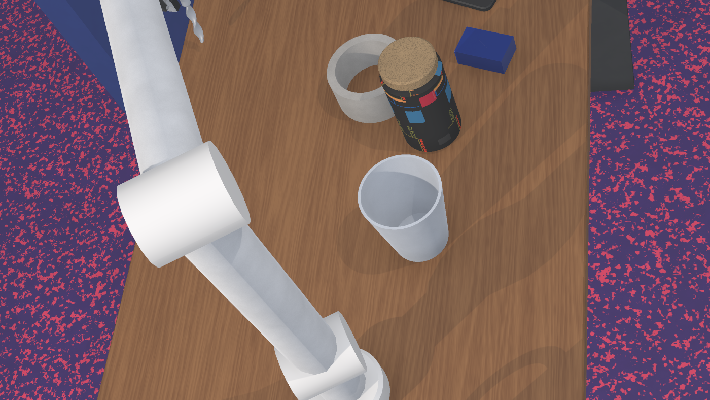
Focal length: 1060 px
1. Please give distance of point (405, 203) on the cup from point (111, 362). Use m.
0.377
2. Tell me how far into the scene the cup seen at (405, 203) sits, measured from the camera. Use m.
1.158
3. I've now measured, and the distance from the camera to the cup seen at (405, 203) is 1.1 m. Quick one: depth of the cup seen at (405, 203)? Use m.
1.1
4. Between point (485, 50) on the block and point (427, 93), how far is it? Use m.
0.144
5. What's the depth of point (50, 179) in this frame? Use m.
2.427
